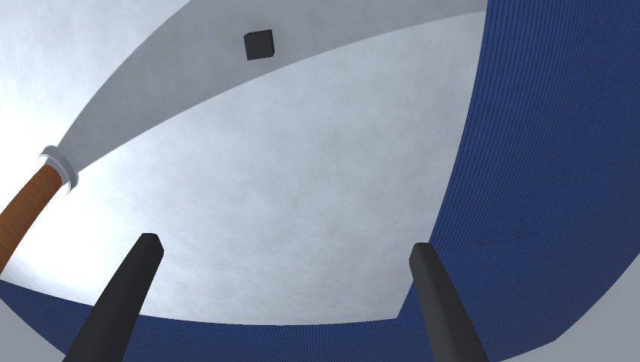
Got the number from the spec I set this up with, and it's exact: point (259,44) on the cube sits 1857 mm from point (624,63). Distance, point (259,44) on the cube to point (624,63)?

1857 mm.

